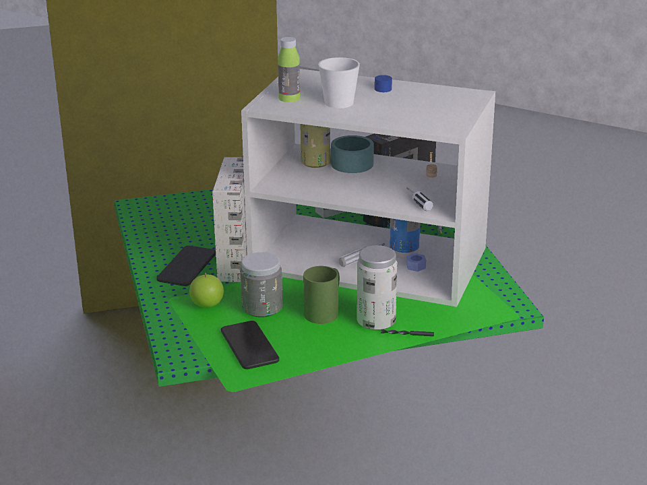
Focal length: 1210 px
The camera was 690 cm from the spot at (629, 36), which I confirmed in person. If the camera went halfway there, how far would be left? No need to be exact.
345 cm
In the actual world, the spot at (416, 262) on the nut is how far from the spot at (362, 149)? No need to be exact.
36 cm
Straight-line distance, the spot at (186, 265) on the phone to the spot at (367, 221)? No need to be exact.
61 cm
